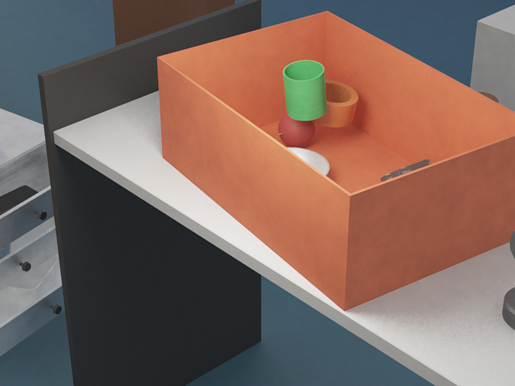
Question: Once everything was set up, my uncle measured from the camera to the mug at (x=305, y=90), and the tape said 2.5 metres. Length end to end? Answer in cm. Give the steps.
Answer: Depth ≈ 250.0 cm (from the question)
Edge pixels: (302, 60), (308, 120)
Span in pixels = sqrt((308 - 302)^2 + (120 - 60)^2) = 60 px
Focal length ≈ 1130 px
Actual span = depth * span in pixels / focal length = 250.0 * 60 / 1130 = 13.3 cm
